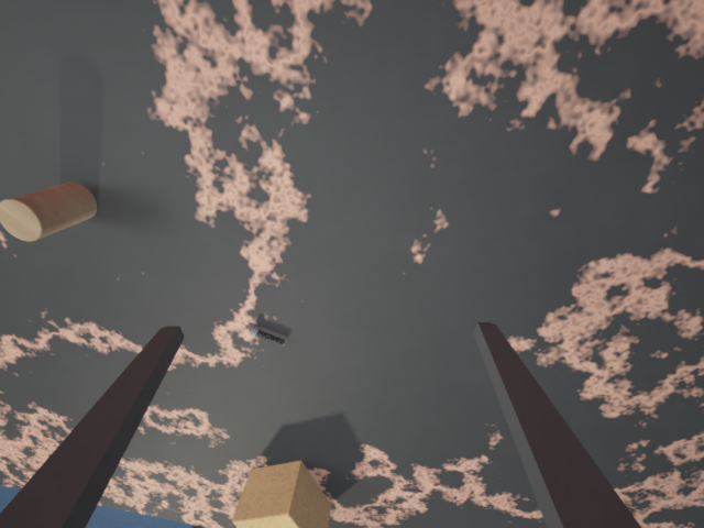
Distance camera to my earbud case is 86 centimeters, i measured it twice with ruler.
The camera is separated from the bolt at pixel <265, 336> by 24.9 centimeters.
